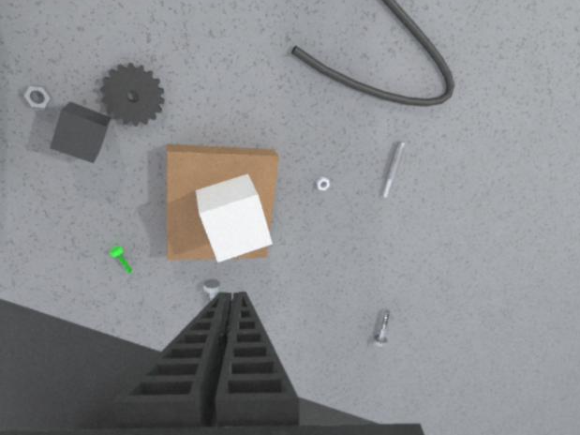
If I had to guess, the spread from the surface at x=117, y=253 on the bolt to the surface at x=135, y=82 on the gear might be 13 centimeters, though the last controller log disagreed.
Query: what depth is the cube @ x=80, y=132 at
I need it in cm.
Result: In camera coordinates, the cube @ x=80, y=132 has a depth of 24.7 cm.
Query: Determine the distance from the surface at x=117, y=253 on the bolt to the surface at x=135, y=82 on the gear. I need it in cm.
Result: Going straight from the surface at x=117, y=253 on the bolt to the surface at x=135, y=82 on the gear covers 13.2 cm.
